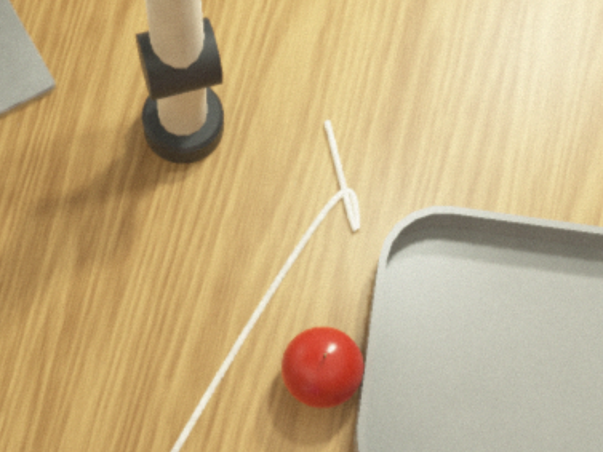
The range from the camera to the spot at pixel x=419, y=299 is 1.45m.
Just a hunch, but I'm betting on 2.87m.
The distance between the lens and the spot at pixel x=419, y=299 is 1.45m.
